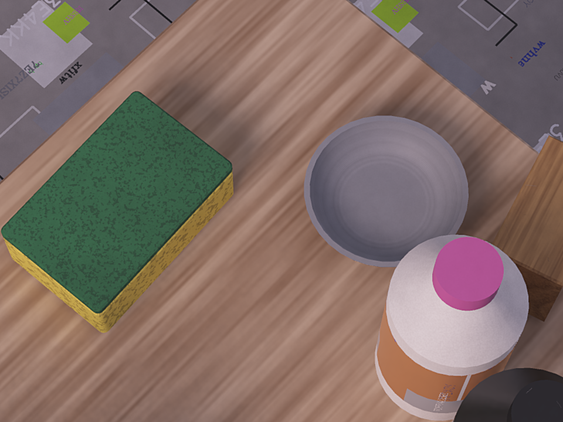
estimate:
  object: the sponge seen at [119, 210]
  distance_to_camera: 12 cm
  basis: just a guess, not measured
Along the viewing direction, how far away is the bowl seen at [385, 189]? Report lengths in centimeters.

approx. 85.8 centimeters

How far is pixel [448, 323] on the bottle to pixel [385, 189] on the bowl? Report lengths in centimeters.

approx. 15.8 centimeters

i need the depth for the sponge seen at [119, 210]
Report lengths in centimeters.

approx. 81.4 centimeters

